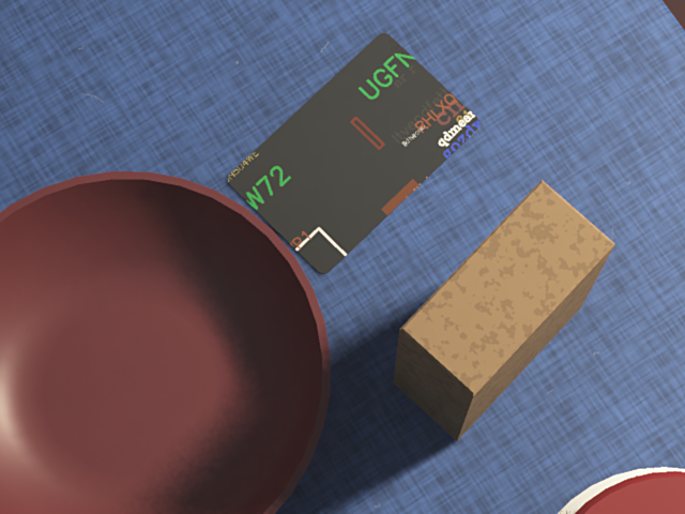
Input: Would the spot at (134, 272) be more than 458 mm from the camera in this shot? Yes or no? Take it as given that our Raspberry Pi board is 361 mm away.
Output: Yes
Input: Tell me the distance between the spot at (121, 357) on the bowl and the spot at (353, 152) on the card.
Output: 118 mm
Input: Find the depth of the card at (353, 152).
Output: 714 mm
